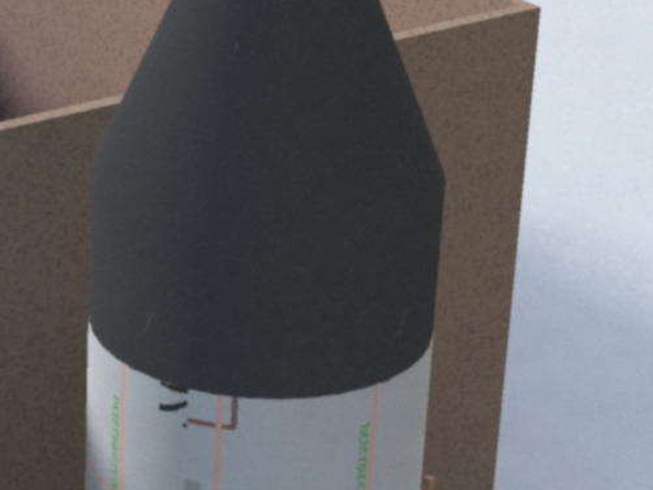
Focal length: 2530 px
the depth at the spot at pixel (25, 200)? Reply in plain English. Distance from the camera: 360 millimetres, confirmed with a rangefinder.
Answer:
360 millimetres from the camera.
